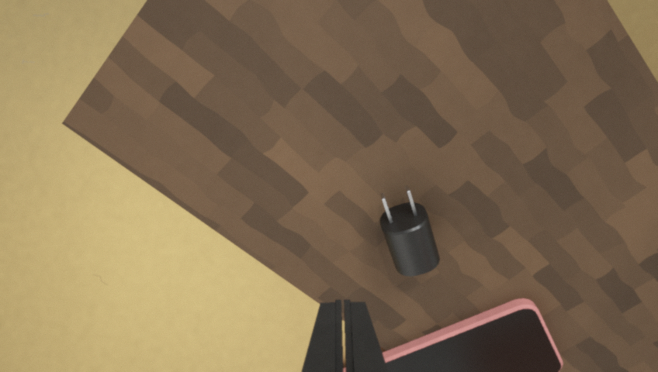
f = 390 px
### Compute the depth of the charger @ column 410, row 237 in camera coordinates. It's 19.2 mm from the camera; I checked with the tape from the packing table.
I think there's been a mix-up: it looks like 19.2 cm, not 19.2 mm.

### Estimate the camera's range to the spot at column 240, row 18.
roughly 16.8 cm

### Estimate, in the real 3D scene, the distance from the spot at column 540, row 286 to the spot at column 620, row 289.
roughly 5.1 cm

